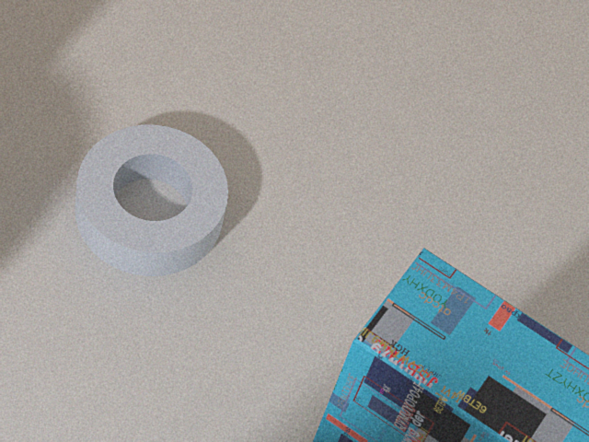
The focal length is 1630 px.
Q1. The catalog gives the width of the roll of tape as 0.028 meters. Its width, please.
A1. 0.028 meters

